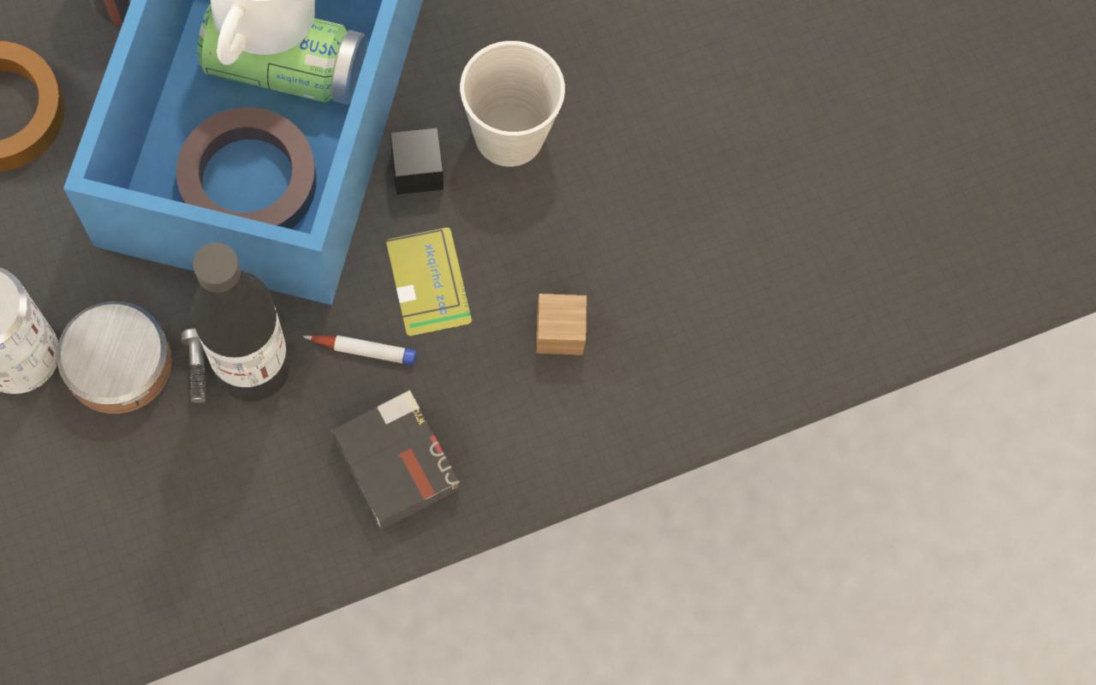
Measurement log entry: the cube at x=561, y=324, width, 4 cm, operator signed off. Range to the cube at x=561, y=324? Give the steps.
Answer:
Physical size = 4.0 cm, as given
Edges: (537, 323), (585, 325)
Apparent size = √((585 - 537)² + (325 - 323)²) = 48 px
Focal length ≈ 1750 px
Depth = focal length · physical size / apparent size = 1750 · 4.0 / 48 = 145.8 cm
